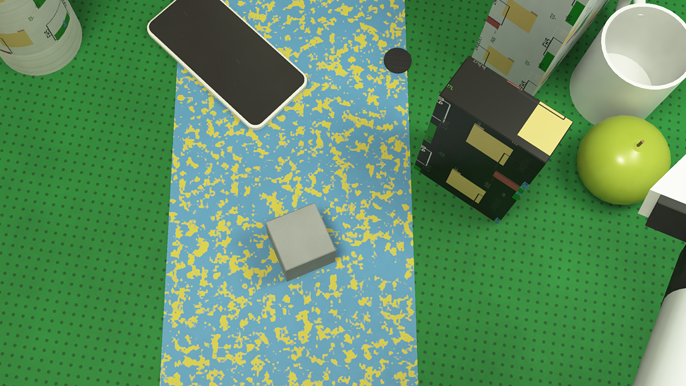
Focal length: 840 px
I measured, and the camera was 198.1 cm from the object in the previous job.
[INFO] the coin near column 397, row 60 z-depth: 77 cm.
